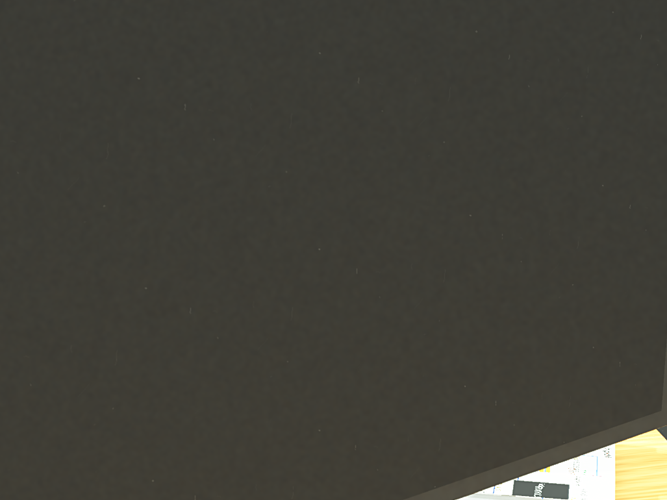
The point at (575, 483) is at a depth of 112.1 centimeters.
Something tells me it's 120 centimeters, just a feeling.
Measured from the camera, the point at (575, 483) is 112.1 centimeters away.
